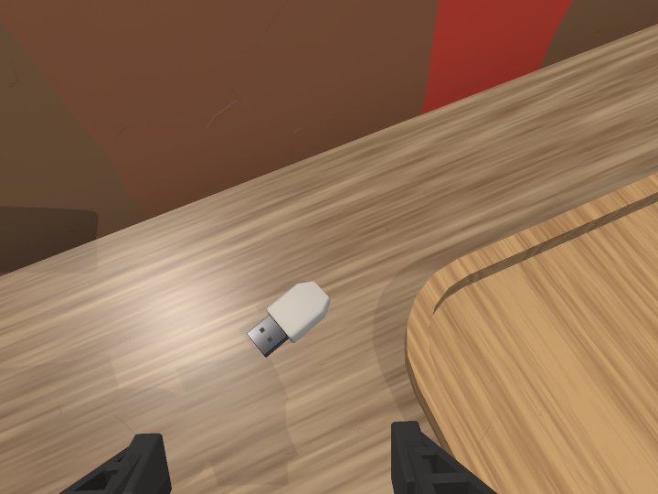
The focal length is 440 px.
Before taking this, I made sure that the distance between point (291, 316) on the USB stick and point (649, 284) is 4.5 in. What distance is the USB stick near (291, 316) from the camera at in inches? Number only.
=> 5.5
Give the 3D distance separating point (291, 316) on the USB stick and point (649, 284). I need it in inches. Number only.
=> 4.5
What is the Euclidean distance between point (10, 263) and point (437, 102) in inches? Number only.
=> 7
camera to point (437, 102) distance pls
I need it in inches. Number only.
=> 7.3
